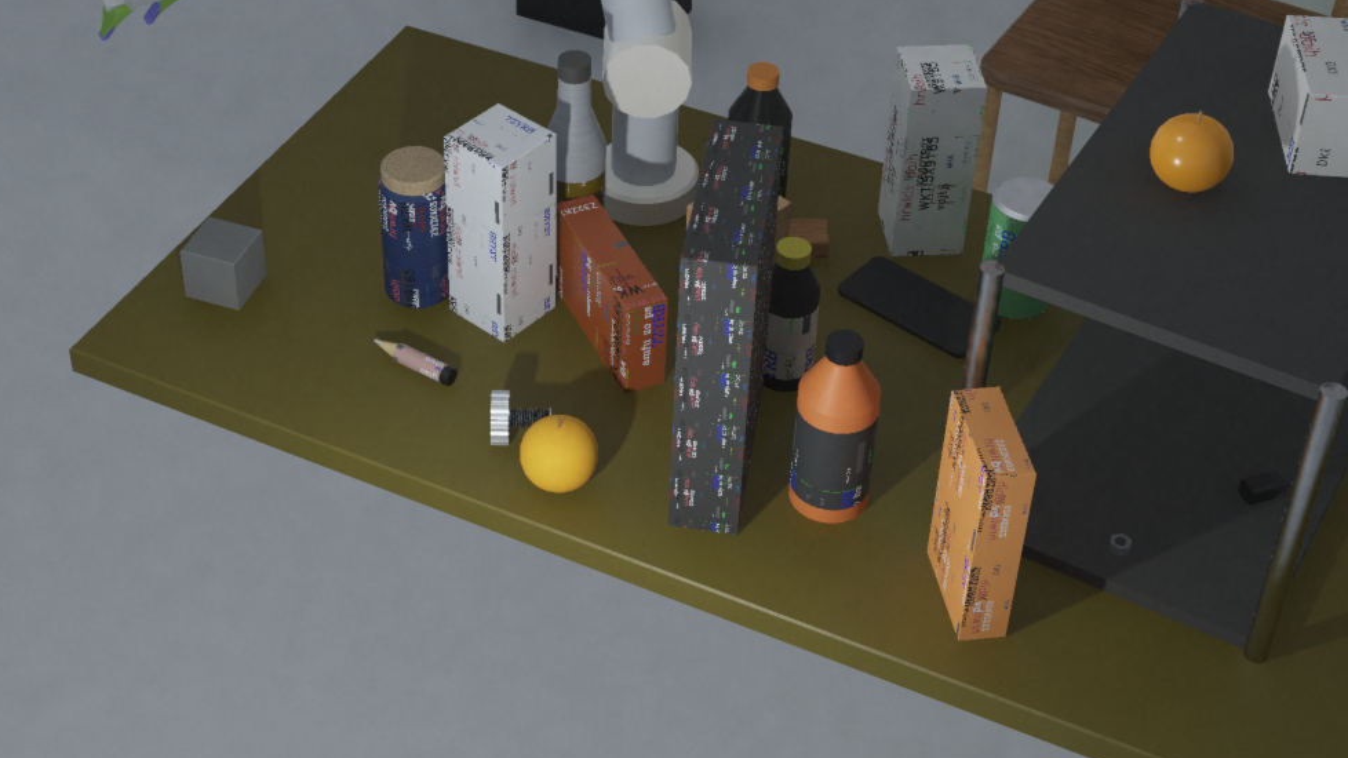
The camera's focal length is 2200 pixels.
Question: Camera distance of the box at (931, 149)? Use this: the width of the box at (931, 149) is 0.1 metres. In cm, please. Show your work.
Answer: Actual span ≈ 10.0 cm (as stated)
Opposite edges: (887, 145), (976, 155)
Apparent span = √((976 - 887)² + (155 - 145)²) = 90 px
Depth = focal length × actual span / apparent span = 2200 × 10.0 / 90 = 244.4 cm
